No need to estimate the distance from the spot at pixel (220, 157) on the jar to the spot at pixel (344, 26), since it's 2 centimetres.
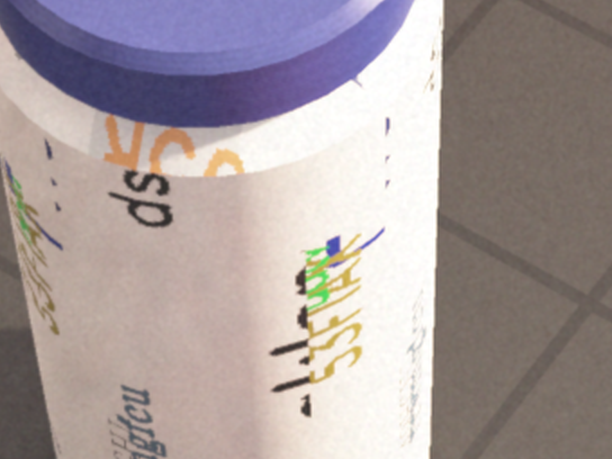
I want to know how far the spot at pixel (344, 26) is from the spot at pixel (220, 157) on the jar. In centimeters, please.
2 centimetres
